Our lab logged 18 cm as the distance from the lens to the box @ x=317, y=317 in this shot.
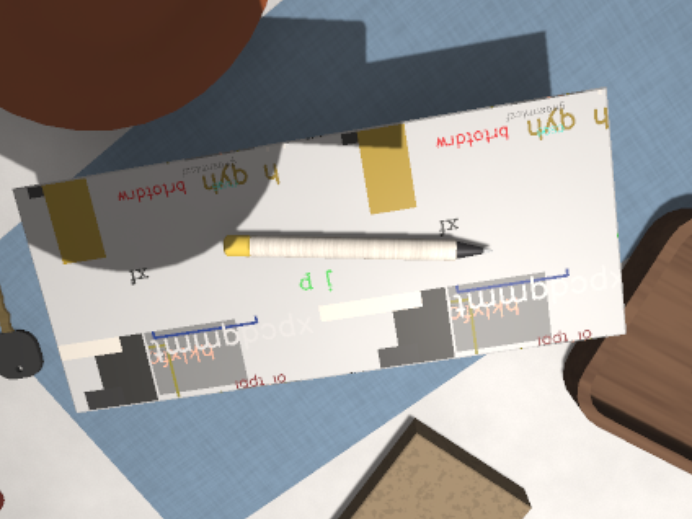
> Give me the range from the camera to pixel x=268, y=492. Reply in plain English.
Depth: 26 cm.
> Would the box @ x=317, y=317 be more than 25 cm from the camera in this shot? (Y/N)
N
